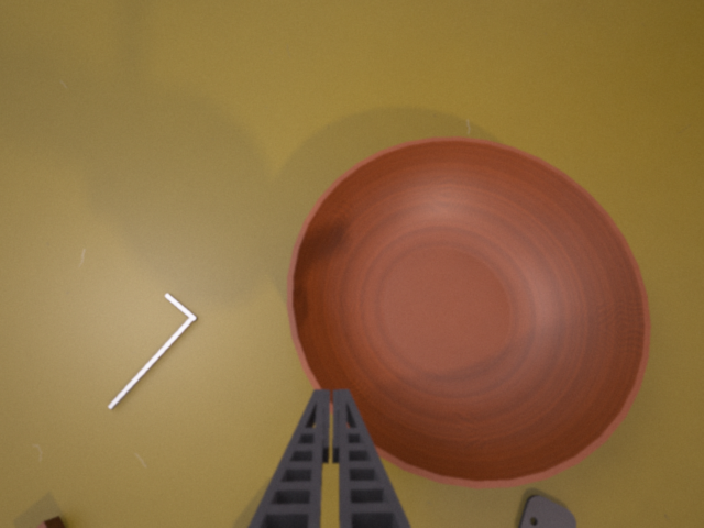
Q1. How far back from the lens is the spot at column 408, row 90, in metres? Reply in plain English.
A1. Maybe 0.318 m.

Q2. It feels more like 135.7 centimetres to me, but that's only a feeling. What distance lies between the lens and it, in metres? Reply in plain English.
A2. That's 0.318 m.

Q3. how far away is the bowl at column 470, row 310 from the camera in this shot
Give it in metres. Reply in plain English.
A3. 0.254 m or so.

